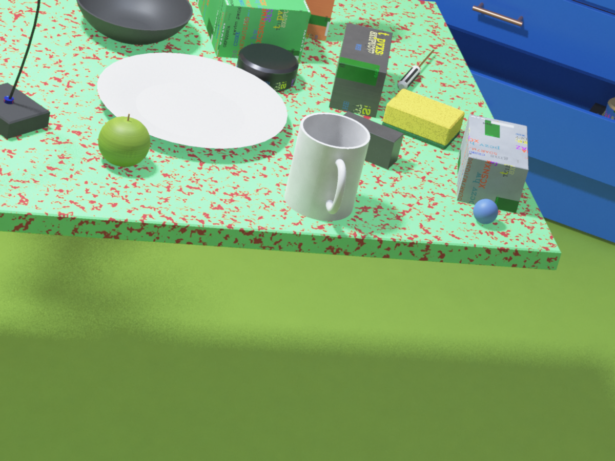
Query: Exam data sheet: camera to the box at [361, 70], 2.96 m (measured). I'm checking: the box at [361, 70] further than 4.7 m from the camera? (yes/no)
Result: No.
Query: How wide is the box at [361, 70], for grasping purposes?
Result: 0.07 m wide.
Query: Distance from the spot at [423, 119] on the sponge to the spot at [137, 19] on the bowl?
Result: It comes to 0.46 m.
